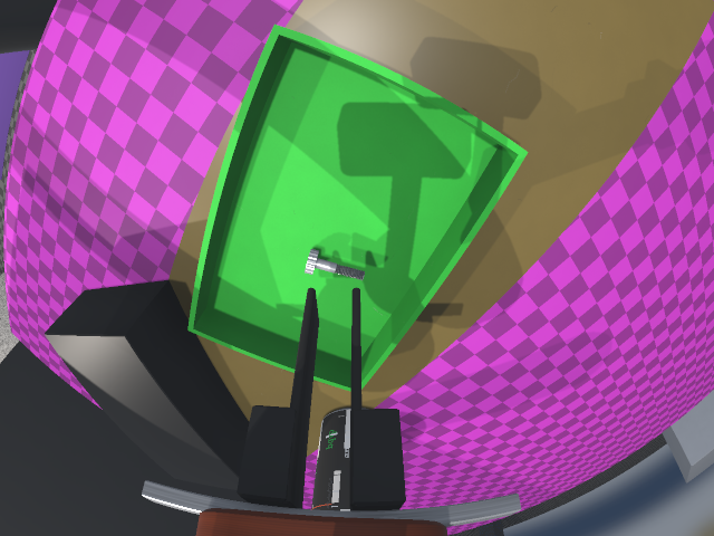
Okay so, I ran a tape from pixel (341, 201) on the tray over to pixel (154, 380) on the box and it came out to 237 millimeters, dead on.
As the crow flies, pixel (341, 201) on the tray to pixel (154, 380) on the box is 237 millimeters.
